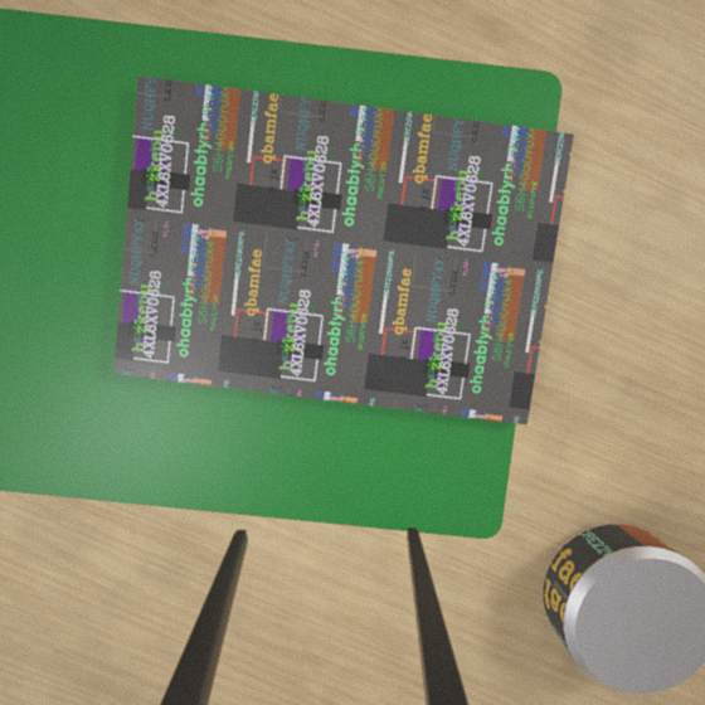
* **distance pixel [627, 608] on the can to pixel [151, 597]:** 10.8 in
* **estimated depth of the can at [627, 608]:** 9.2 in
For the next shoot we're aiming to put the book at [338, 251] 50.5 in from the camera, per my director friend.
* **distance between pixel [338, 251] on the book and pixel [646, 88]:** 7.7 in
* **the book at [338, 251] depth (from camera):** 9.5 in
